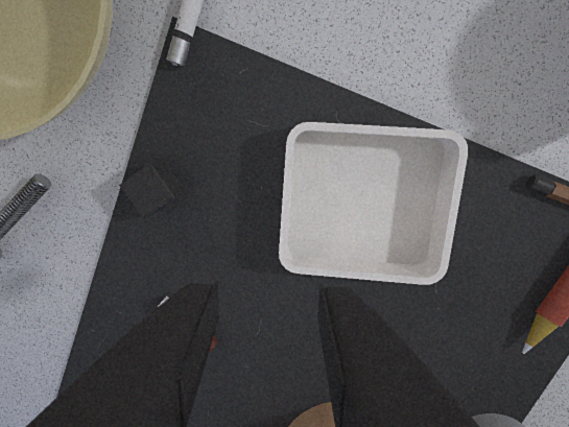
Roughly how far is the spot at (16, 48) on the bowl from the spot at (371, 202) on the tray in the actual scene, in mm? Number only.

237

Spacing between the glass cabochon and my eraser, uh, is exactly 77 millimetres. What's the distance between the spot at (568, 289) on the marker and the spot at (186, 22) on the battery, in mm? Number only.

268

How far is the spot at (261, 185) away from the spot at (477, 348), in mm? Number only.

177

